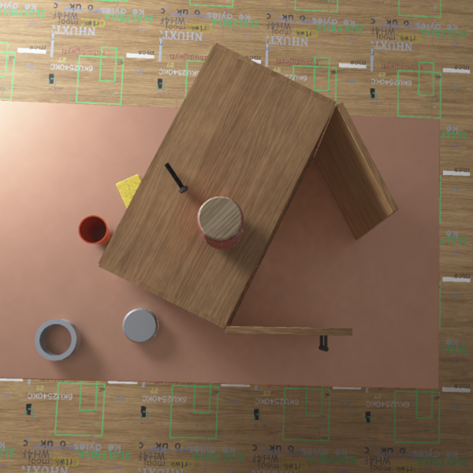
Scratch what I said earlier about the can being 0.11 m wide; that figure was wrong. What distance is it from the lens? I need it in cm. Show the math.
Physical size ~ 8.6 cm
Edge pixels: (122, 325), (158, 325)
Apparent size = 158 - 122 = 36 px
Focal length ~ 750 px
Depth = focal length * physical size / apparent size = 750 * 8.6 / 36 = 179.2 cm
